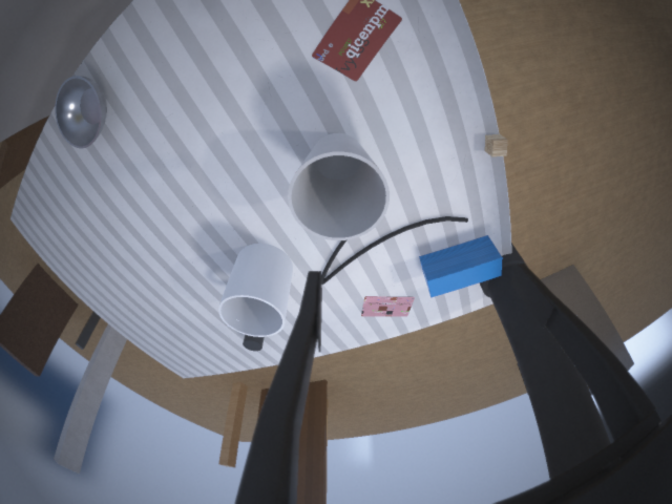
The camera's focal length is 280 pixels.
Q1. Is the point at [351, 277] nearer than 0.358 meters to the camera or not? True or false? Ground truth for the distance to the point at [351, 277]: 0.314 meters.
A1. true

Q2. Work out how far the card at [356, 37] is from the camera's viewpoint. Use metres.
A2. roughly 0.161 meters

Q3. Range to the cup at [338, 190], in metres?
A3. roughly 0.224 meters

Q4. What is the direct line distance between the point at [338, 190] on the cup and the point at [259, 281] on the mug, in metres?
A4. roughly 0.105 meters

